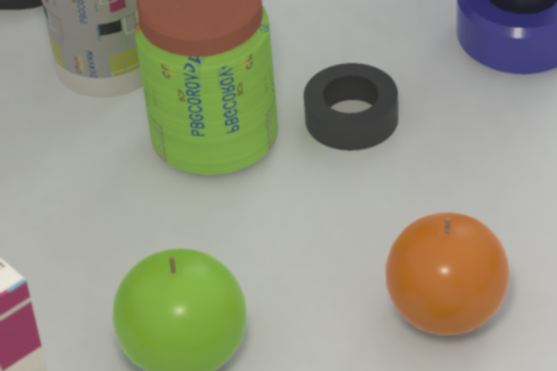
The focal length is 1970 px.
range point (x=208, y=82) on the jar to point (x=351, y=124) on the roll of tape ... 9.5 centimeters
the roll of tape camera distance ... 110.8 centimeters
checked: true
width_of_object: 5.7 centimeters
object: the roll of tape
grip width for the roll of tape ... 5.7 centimeters
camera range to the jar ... 113.2 centimeters
